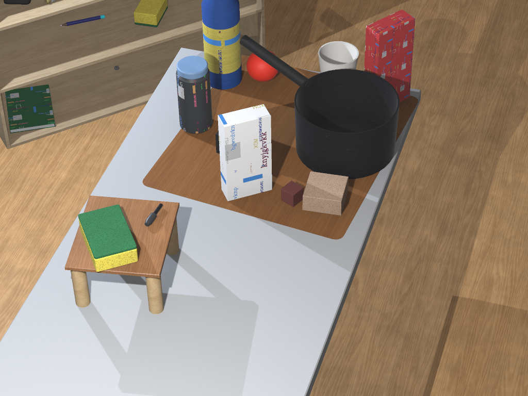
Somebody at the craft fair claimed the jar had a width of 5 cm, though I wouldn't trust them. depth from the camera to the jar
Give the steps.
Physical span ≈ 6.4 cm
Opposite edges: (177, 96), (210, 93)
Span in the image = √((210 - 177)² + (96 - 93)²) = 33 px
Focal length ≈ 1340 px
Depth = focal length · physical span / span in the image = 1340 · 6.4 / 33 = 259.9 cm
